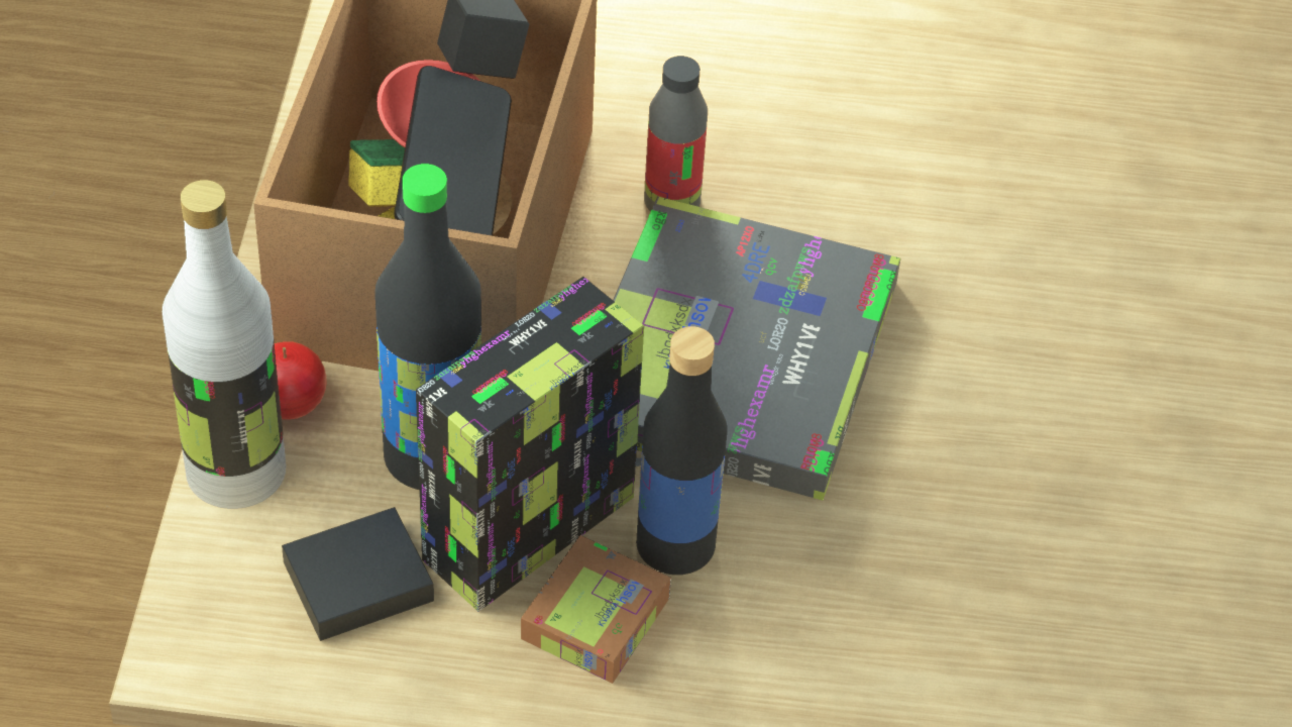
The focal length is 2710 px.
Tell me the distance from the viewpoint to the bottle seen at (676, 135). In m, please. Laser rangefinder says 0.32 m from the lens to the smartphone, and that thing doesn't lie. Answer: 2.2 m from the camera.
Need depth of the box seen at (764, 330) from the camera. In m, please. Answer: That's 2.1 m.
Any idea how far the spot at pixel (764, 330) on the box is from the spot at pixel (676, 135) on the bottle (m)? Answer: roughly 0.2 m
